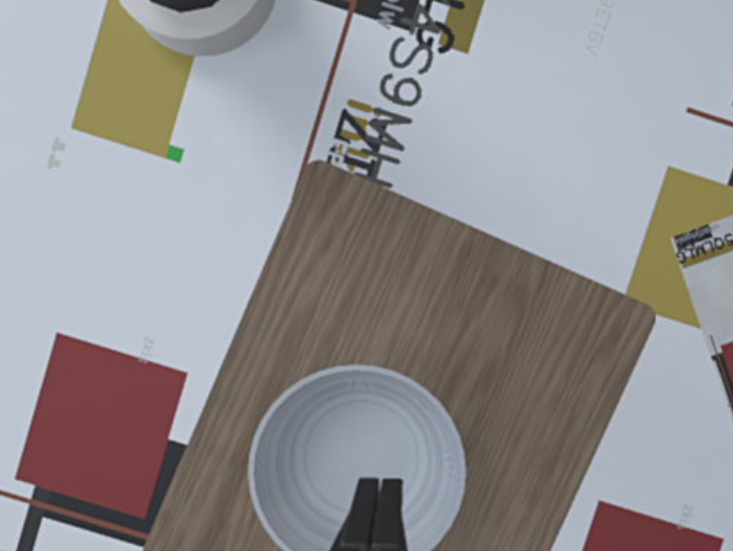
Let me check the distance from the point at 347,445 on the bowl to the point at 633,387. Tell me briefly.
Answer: Somewhere around 17.7 cm.
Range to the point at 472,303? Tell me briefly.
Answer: Estimated at 25.6 cm.
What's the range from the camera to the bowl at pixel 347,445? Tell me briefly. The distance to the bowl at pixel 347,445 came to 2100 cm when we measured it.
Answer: Roughly 25.5 cm. The 2100 cm figure must have the wrong number or unit.
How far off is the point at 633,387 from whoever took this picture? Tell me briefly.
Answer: Its depth is about 24.4 cm.
